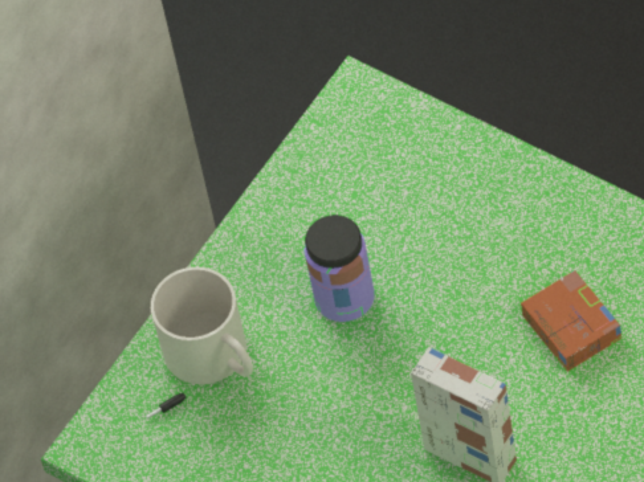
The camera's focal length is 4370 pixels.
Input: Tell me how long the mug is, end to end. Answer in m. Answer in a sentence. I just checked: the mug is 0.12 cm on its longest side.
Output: It looks closer to 0.12 meters, so I'd double-check that 0.12 cm.
